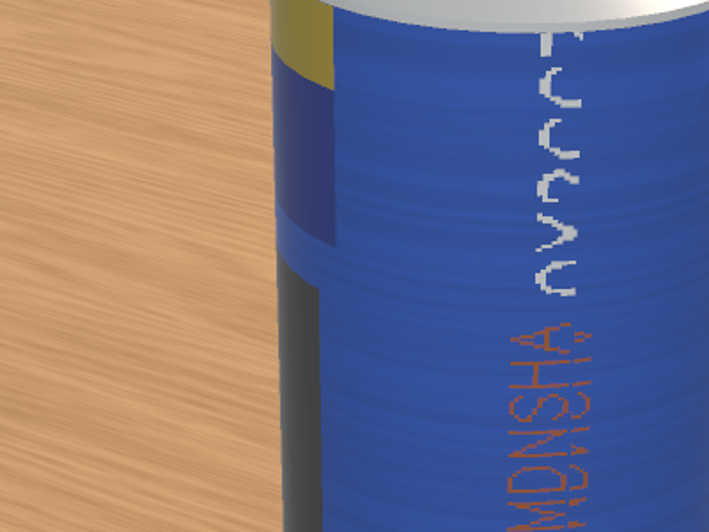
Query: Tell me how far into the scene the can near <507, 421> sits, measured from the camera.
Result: It's roughly 0.27 m from the lens.
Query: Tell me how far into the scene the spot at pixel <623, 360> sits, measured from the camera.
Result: I'd estimate 0.27 m.
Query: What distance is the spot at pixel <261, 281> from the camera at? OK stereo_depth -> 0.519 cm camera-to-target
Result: 0.519 cm can't be right. It looks like about 0.519 m.
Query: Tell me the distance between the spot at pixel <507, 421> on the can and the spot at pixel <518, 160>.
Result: 0.029 m or so.
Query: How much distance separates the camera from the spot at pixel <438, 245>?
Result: Close to 0.264 m.
